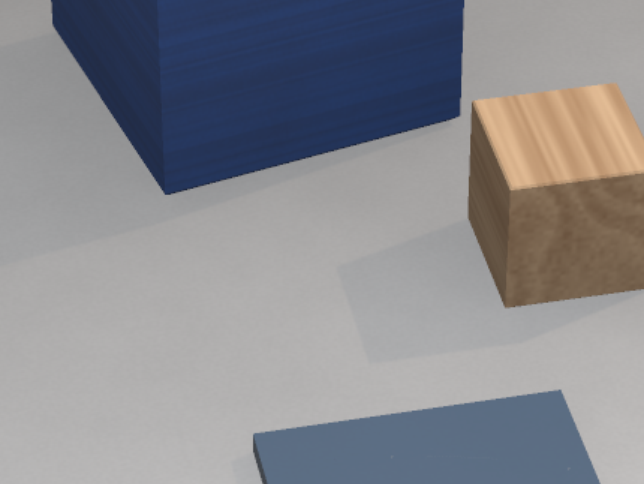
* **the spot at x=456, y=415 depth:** 0.46m.
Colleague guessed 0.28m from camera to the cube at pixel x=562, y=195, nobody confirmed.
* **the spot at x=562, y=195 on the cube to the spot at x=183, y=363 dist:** 0.07m.
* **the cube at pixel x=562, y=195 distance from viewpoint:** 0.48m.
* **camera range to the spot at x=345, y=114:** 0.52m.
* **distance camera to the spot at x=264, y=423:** 0.47m.
